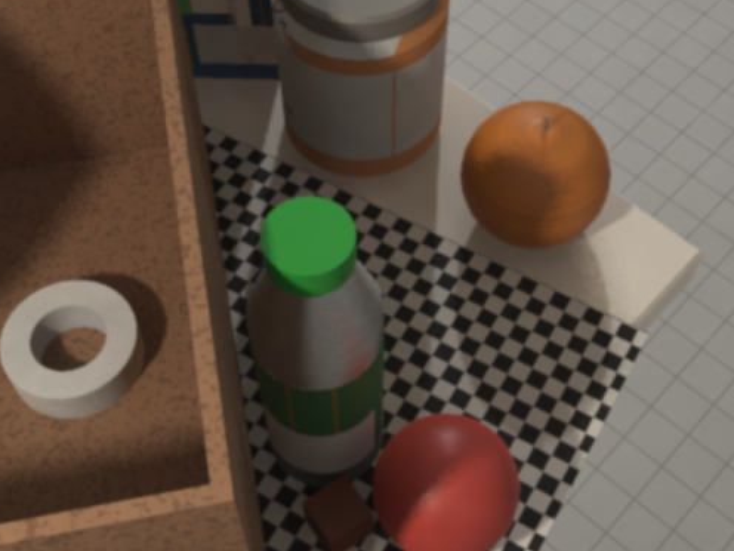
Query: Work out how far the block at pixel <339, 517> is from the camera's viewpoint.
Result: It's roughly 441 mm from the lens.
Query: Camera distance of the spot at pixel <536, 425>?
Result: The depth is 483 mm.
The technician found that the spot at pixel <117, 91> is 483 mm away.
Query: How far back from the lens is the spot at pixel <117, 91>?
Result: From what you told me, 483 mm.
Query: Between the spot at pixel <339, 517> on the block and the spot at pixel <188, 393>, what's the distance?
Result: I get 85 mm.
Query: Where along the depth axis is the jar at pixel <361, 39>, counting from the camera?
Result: The camera is 438 mm from the jar at pixel <361, 39>.
